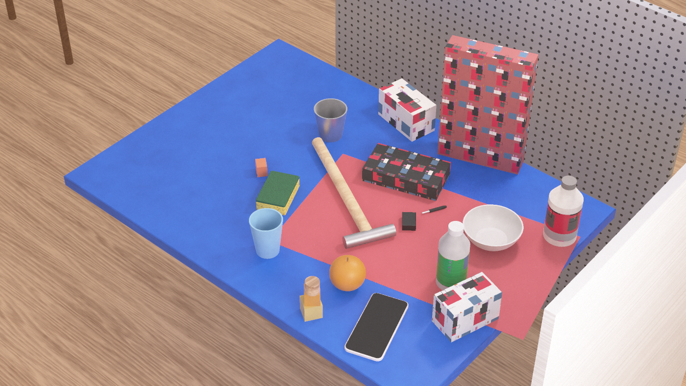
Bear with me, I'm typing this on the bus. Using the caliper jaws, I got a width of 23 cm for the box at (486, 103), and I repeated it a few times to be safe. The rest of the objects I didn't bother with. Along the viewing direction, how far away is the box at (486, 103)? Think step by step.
Real size ≈ 23.0 cm (given)
Endpoints: (441, 98), (530, 111)
Size in the image = √((530 − 441)² + (111 − 98)²) = 90 px
Focal length ≈ 1160 px
Distance = focal length × real size ÷ size in the image = 1160 × 23.0 ÷ 90 = 296.4 cm
